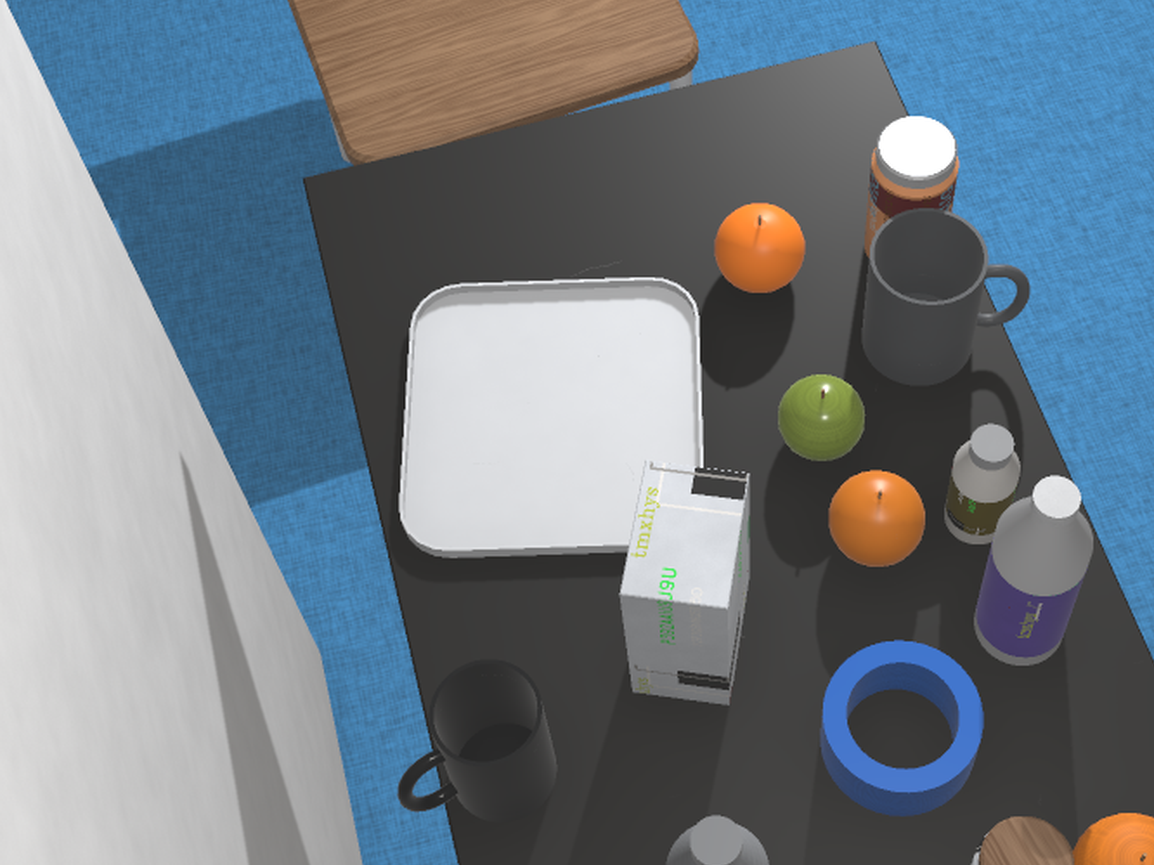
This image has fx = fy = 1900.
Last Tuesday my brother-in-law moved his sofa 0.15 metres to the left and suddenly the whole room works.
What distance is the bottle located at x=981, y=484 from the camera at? Approx. 1.33 metres
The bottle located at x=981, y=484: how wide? Approx. 0.04 metres
